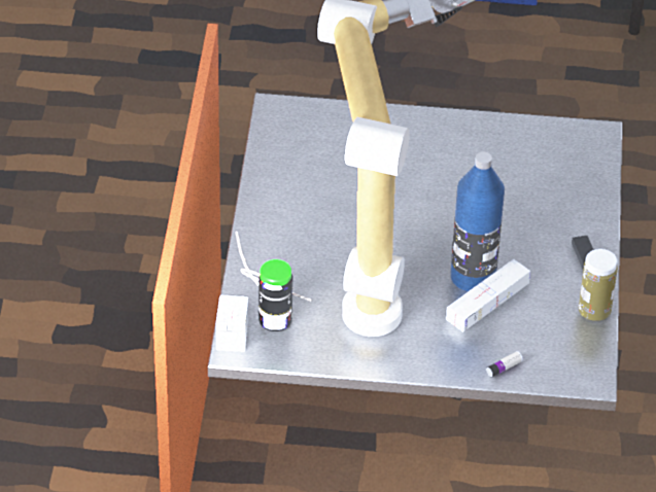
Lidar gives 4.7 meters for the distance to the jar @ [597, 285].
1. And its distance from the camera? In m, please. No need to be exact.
4.7
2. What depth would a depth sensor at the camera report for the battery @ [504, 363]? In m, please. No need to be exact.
4.7
